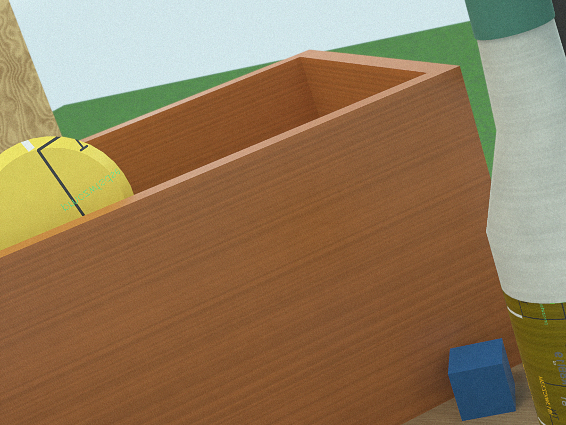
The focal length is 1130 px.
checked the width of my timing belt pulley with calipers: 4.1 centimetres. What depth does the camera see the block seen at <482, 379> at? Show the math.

Real span ≈ 3.3 cm
Endpoints: (451, 386), (512, 374)
Span in pixels = √((512 − 451)² + (386 − 374)²) = 62 px
Depth = focal length × real span ÷ span in pixels = 1130 × 3.3 ÷ 62 = 60.1 cm
